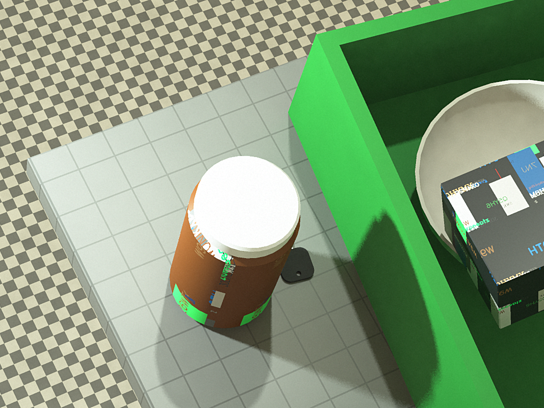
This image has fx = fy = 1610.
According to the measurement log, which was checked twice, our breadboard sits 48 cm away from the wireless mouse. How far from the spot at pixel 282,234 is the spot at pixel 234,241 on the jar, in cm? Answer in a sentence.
Between the spot at pixel 234,241 on the jar and the spot at pixel 282,234, the distance is 3.4 cm.

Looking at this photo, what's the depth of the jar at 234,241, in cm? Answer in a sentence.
The depth at the jar at 234,241 is 108.8 cm.

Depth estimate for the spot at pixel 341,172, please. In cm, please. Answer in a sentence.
In camera coordinates, the spot at pixel 341,172 has a depth of 122.6 cm.

